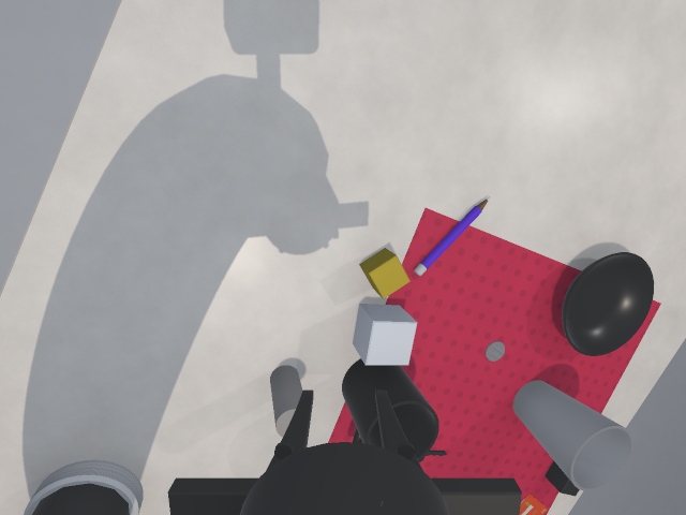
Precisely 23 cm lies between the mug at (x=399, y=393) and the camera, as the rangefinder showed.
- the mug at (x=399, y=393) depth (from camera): 23 cm
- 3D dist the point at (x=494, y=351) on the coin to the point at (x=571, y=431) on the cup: 7 cm
